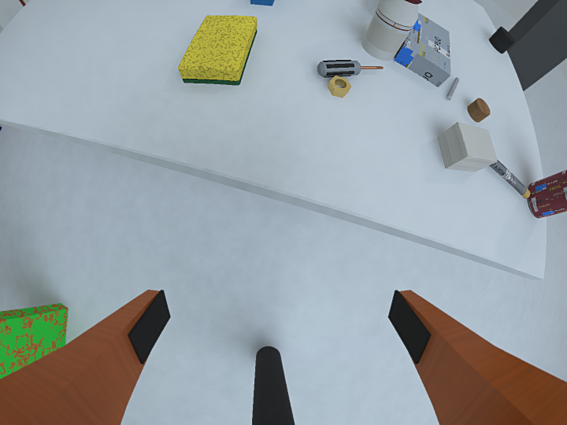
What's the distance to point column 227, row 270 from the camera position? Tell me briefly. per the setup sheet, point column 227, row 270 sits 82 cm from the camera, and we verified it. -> According to the information above, 82 cm.
